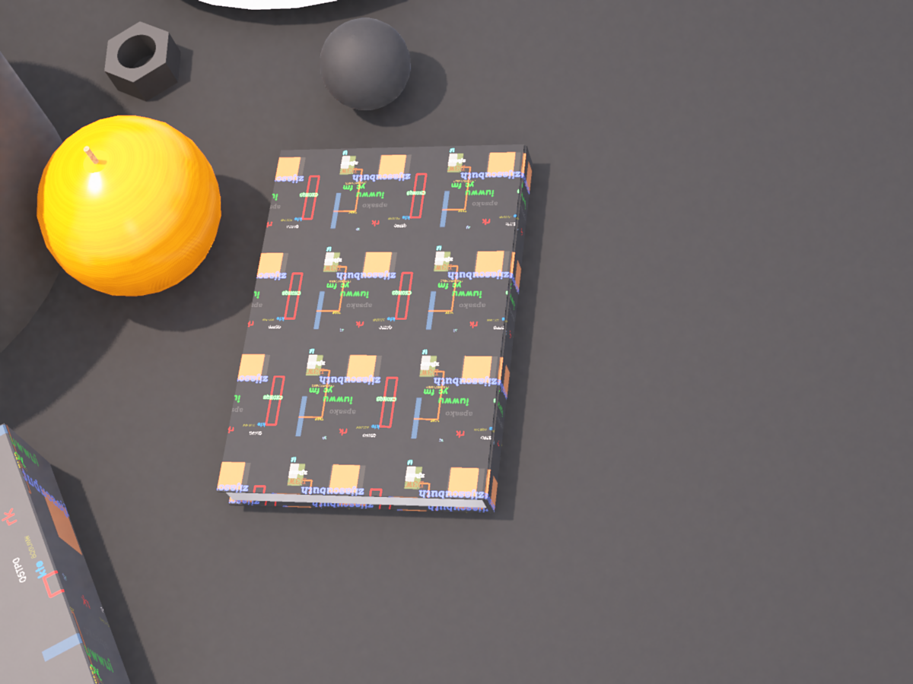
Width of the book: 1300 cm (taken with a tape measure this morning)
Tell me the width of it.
That 1300 cm doesn't fit this picture. I'd estimate 12 cm.
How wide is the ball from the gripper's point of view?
~4.2 cm
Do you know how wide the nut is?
~3.6 cm
